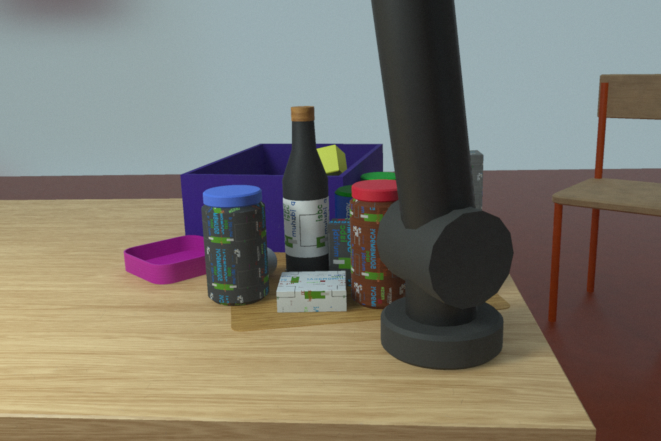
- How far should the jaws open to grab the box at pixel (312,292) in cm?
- 8.2 cm.
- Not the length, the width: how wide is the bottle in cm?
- 5.8 cm.
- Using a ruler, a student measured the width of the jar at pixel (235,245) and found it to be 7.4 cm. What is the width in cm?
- 7.4 cm.
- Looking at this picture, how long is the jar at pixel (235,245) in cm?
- 14.5 cm.
